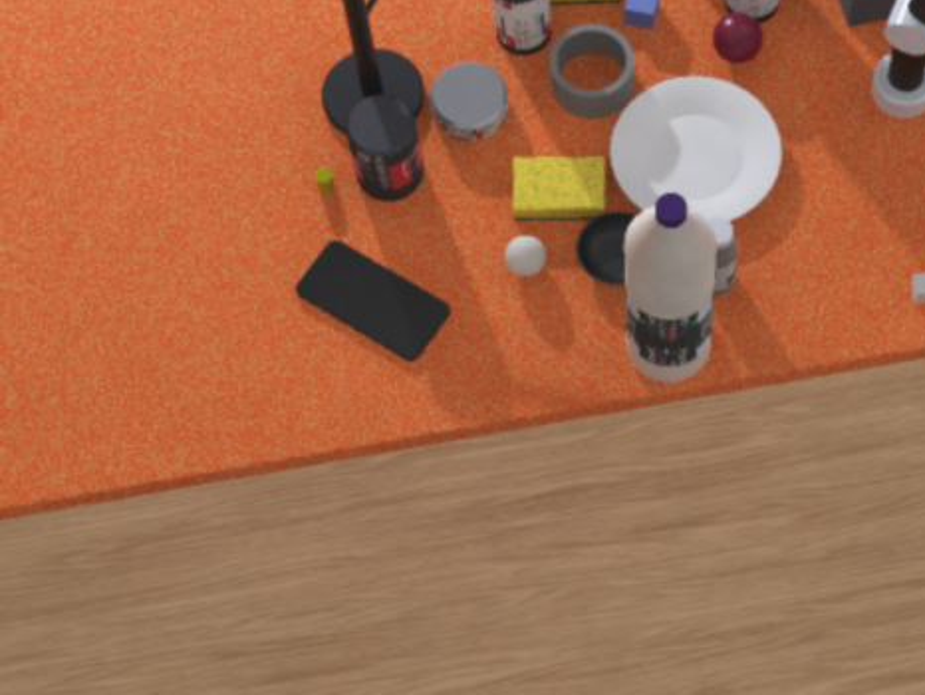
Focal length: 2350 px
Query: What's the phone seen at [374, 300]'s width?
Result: 7 centimeters.
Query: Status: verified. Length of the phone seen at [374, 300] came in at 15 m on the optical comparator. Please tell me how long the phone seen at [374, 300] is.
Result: 15 m can't be right. It looks like about 15 centimeters.
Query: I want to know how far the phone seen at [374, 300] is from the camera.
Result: 247 centimeters.
